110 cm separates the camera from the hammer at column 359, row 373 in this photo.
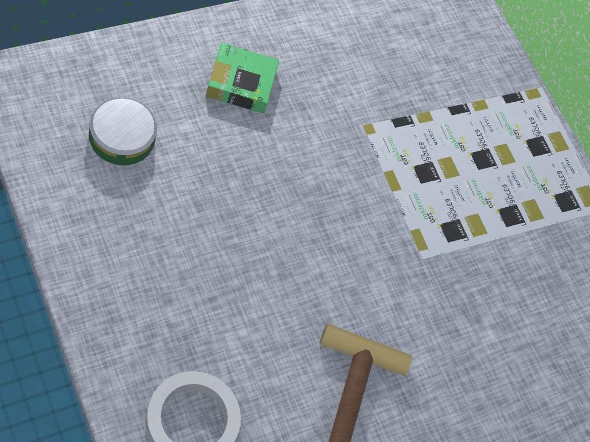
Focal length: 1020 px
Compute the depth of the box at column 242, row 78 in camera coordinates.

roughly 124 cm

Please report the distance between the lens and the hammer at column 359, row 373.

110 cm

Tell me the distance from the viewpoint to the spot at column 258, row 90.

roughly 123.7 cm

